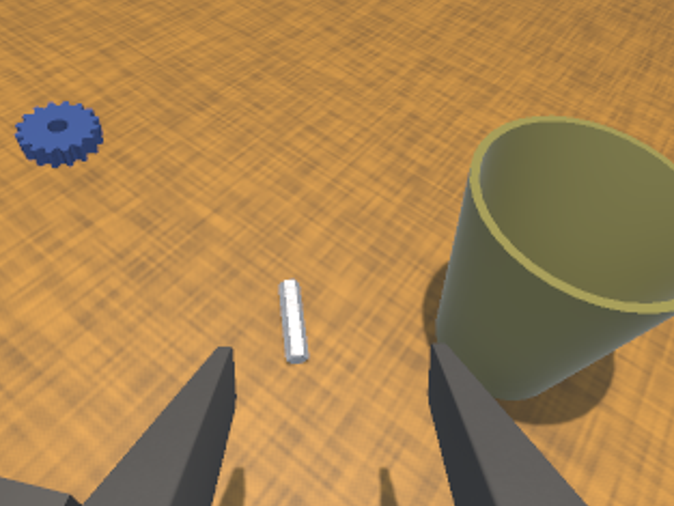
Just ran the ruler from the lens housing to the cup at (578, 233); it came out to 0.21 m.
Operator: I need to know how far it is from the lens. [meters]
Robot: 0.21 m
